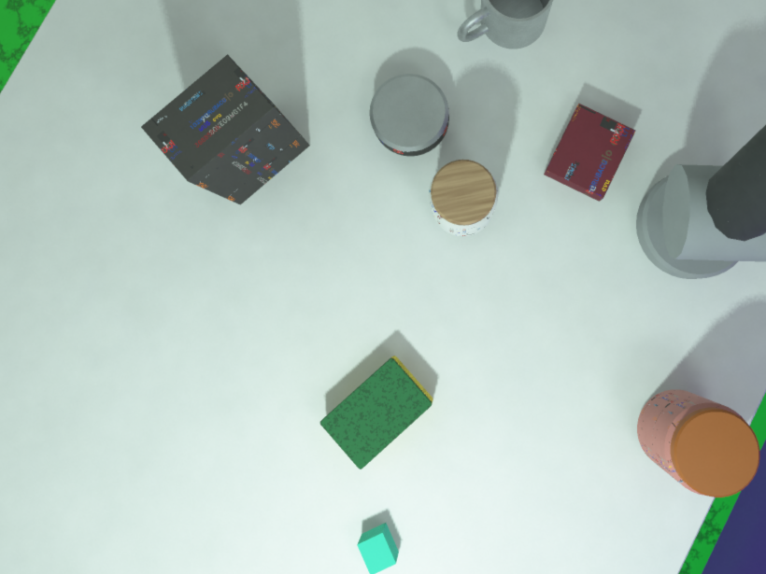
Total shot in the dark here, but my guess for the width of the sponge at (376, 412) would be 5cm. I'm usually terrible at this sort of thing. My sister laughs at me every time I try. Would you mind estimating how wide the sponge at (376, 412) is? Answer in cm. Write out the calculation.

Depth: about 76.5 cm
Endpoints: (356, 388), (397, 435)
Size in the image = sqrt((397 - 356)^2 + (435 - 388)^2) = 62 px
Focal length: about 750 px
Actual size = depth * size in the image / focal length = 76.5 * 62 / 750 = 6.3 cm
